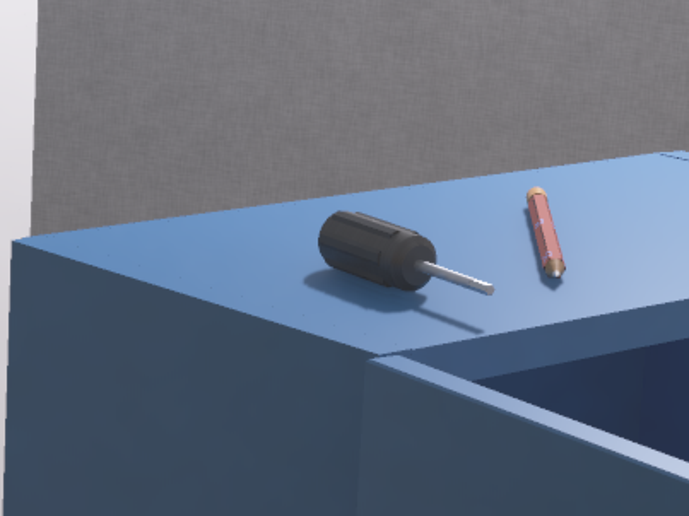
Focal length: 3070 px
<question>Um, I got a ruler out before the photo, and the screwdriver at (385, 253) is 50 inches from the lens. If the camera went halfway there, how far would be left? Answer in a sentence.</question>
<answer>That comes to 25 inches.</answer>
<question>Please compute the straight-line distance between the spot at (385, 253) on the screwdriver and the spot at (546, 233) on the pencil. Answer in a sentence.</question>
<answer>Going straight from the spot at (385, 253) on the screwdriver to the spot at (546, 233) on the pencil covers 4.8 inches.</answer>
